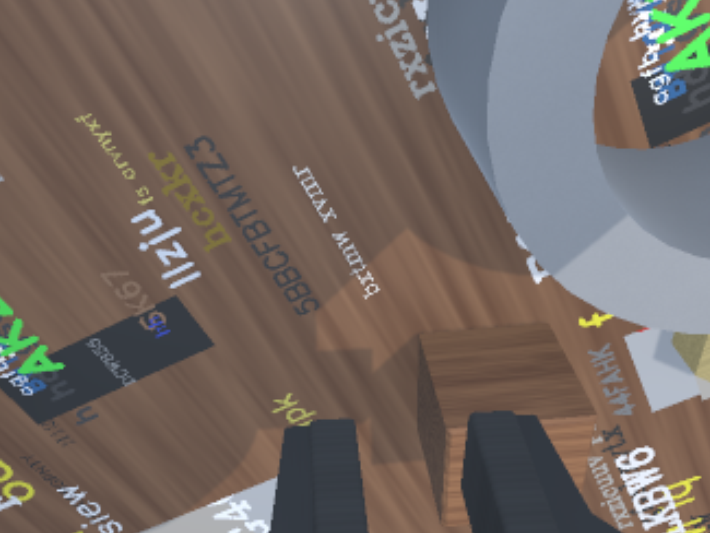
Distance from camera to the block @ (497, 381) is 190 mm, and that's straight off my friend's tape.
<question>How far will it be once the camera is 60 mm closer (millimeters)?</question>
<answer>130 mm</answer>
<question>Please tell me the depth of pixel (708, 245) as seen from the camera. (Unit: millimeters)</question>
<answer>145 mm</answer>
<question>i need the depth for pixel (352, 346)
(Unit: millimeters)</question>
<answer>206 mm</answer>
